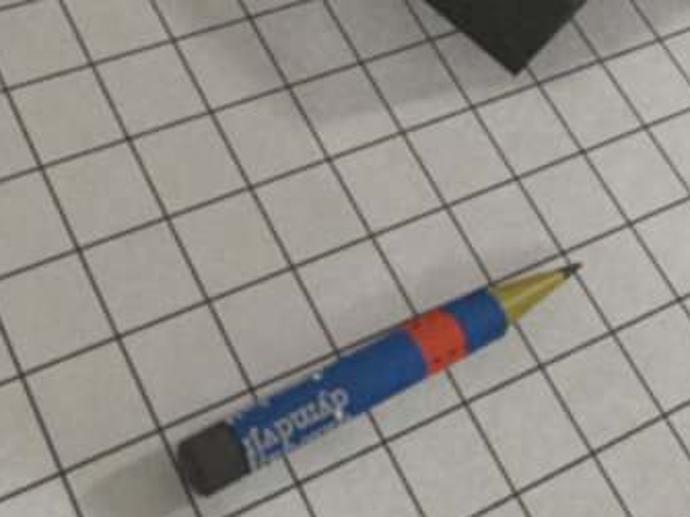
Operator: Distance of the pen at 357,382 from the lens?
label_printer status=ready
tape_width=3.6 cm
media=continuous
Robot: 19.9 cm.
